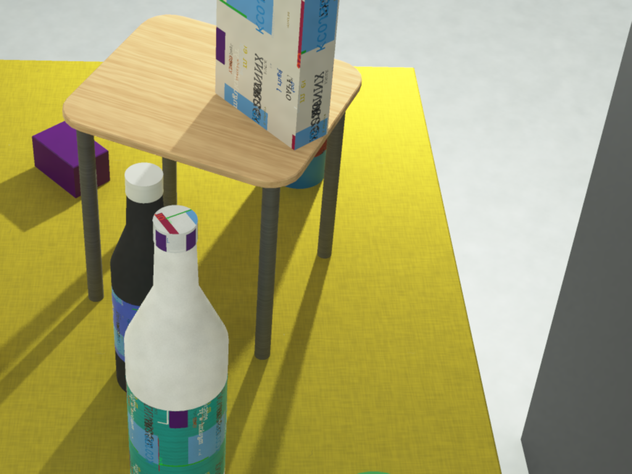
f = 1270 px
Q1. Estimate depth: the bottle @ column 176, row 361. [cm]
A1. 90 cm

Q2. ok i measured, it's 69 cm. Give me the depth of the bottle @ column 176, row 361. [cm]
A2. 69 cm

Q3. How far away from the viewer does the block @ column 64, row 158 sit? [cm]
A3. 101 cm

